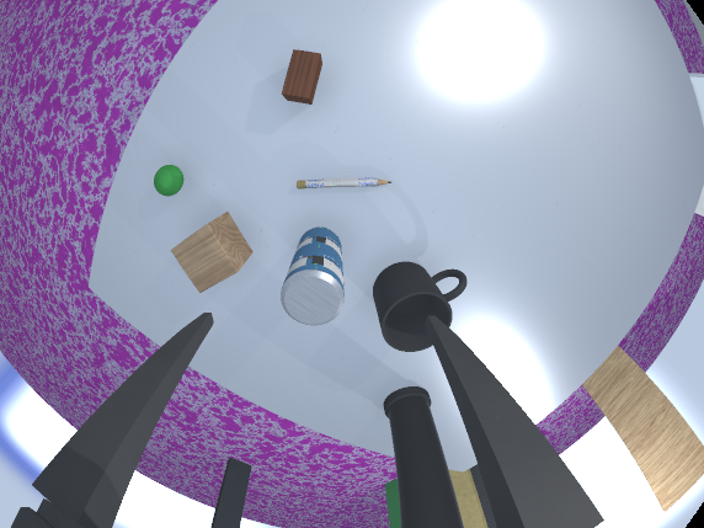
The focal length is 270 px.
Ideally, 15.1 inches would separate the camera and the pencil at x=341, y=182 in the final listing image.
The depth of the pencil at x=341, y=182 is 11.8 inches.
